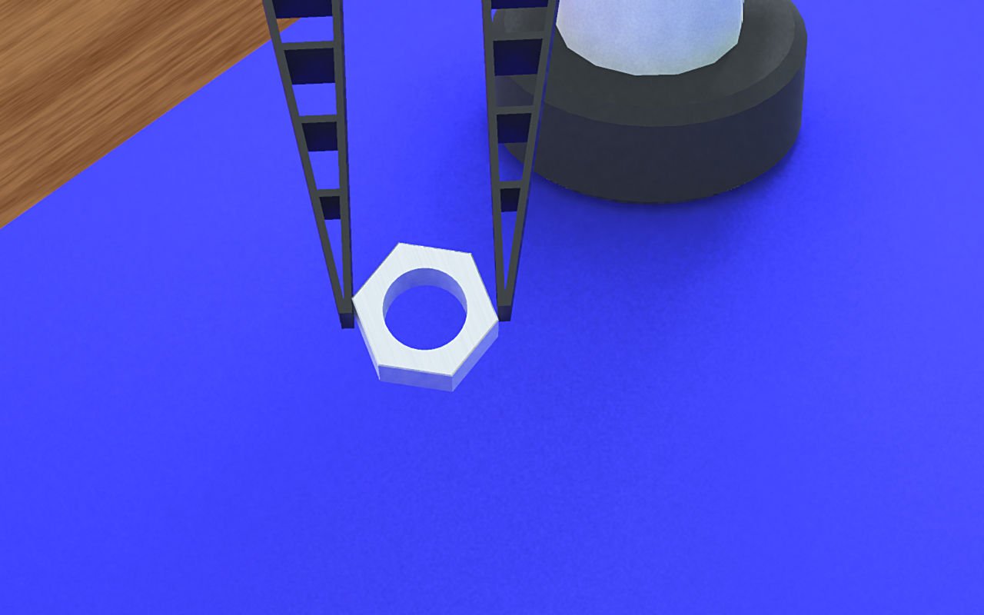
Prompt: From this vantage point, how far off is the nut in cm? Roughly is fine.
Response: roughly 67 cm

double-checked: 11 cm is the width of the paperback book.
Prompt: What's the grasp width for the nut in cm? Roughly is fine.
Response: roughly 3 cm

